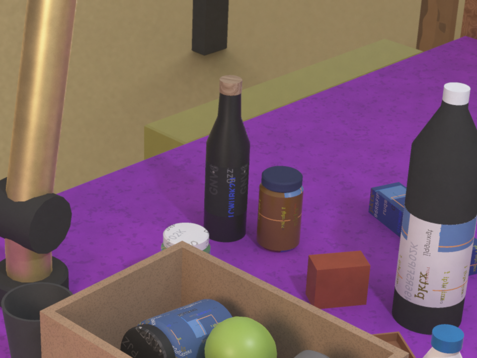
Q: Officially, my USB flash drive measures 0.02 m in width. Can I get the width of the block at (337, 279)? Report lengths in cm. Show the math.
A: Distance ≈ 148.7 cm
Edge pixels: (306, 282), (368, 277)
Span in the image = √((368 - 306)² + (282 - 277)²) = 62 px
Focal length ≈ 1170 px
Actual span = distance · span in the image / focal length = 148.7 · 62 / 1170 = 7.9 cm
